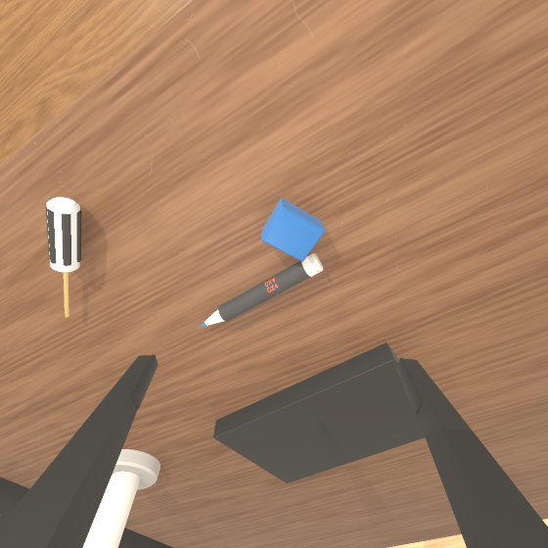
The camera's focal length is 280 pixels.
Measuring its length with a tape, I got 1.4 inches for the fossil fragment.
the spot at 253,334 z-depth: 11.8 inches
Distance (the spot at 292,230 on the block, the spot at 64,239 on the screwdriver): 6.9 inches
